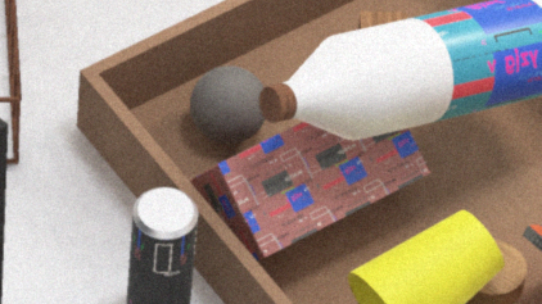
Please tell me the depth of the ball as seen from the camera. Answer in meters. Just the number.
3.86

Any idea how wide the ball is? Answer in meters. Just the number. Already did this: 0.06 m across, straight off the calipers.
0.06

